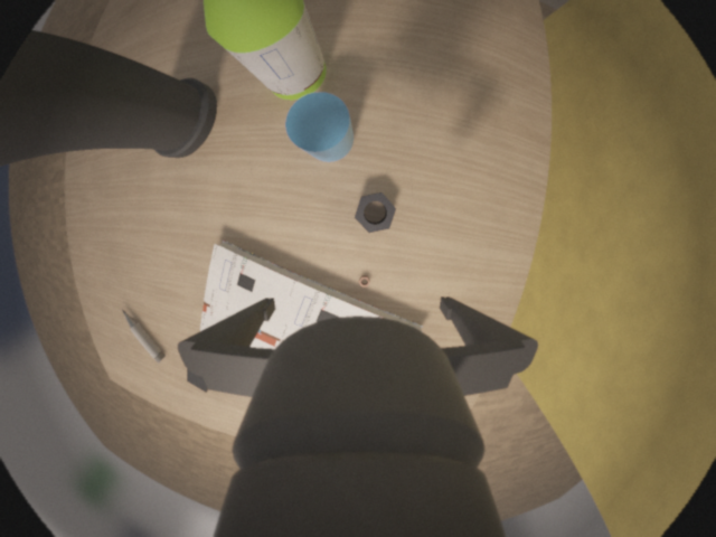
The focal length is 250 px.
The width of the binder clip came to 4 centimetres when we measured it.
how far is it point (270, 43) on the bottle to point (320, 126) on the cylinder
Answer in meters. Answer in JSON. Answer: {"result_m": 0.066}
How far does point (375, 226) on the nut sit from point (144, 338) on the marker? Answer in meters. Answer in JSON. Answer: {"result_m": 0.368}
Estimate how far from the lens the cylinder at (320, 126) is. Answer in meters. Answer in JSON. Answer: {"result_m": 0.146}
